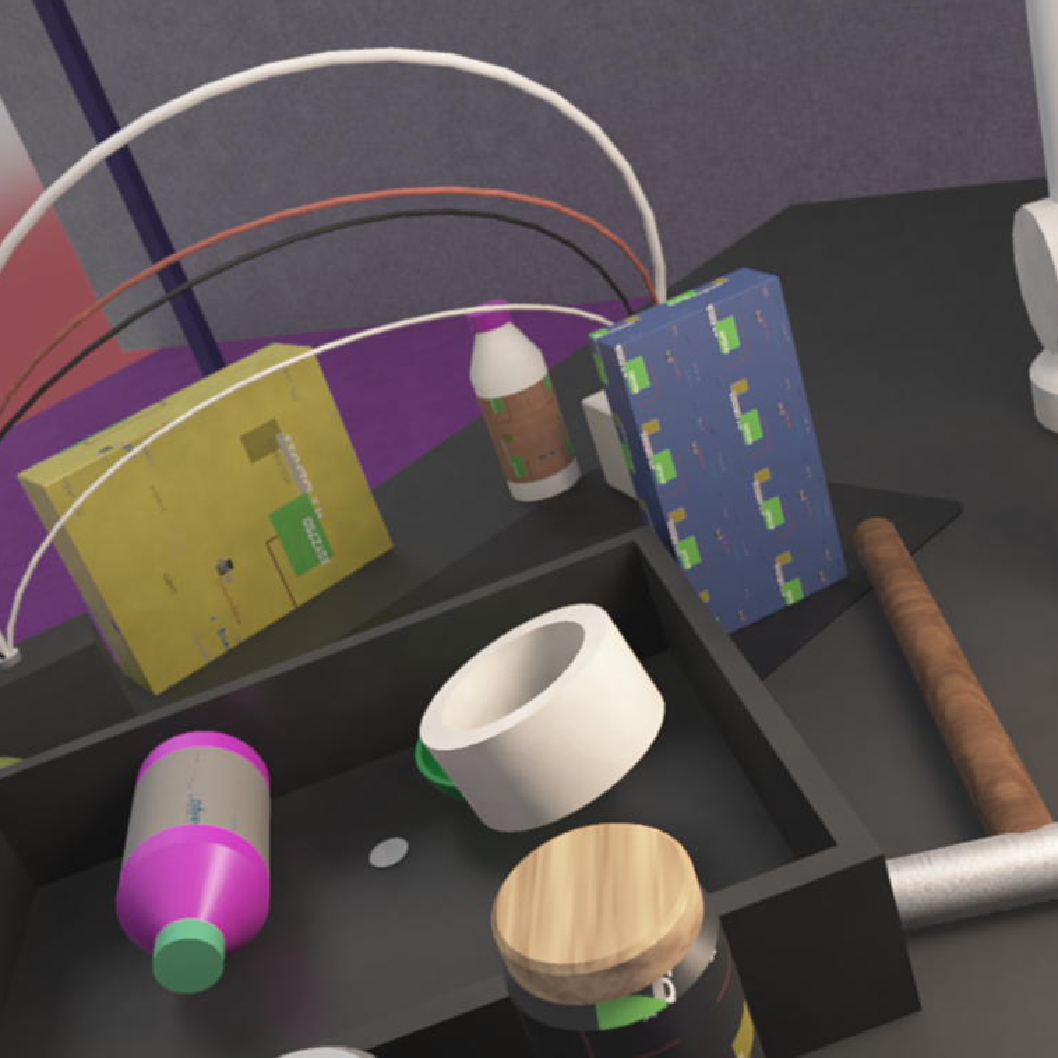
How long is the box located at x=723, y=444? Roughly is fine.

0.18 m

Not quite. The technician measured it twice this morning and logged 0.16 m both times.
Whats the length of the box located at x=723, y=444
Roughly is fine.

0.16 m

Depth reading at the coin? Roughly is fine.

0.56 m

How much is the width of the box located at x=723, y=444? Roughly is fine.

0.09 m

